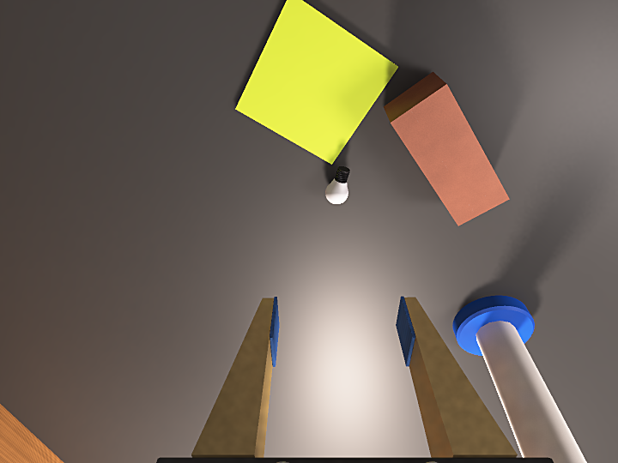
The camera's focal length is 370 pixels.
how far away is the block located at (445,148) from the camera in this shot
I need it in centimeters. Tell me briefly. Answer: It's about 29.6 cm away.
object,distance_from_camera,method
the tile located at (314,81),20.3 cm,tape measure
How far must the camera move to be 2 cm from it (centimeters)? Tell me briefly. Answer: That comes to 18.3 cm.
